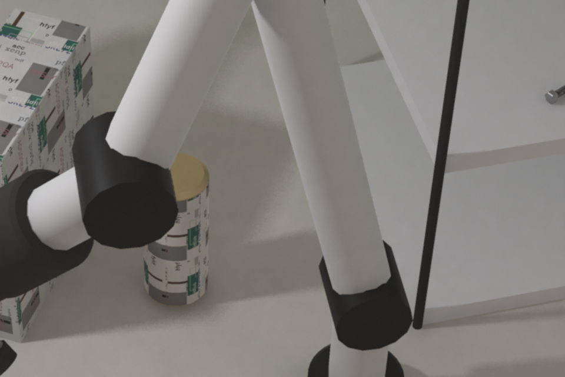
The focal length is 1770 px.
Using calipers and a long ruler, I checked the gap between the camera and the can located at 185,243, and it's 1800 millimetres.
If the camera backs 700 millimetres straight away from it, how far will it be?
That comes to 2500 millimetres.
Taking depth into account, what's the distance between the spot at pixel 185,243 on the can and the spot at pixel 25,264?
A straight line from the spot at pixel 185,243 on the can to the spot at pixel 25,264 would be 393 millimetres long.
